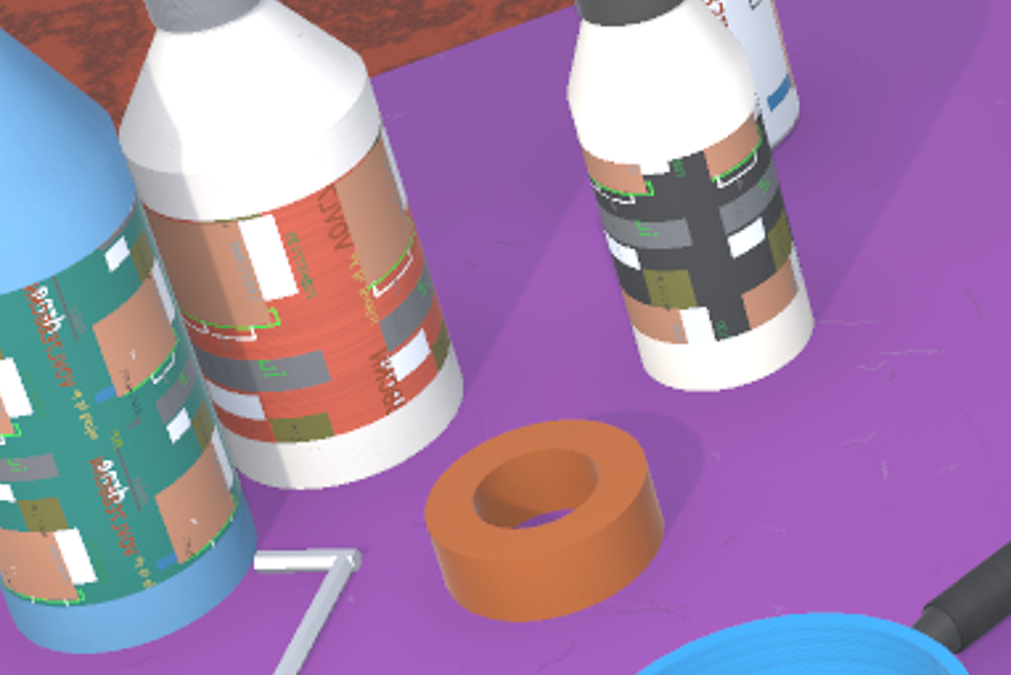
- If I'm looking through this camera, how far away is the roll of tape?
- 91.9 centimetres
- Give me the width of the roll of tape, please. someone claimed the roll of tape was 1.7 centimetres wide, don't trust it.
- 5.5 centimetres
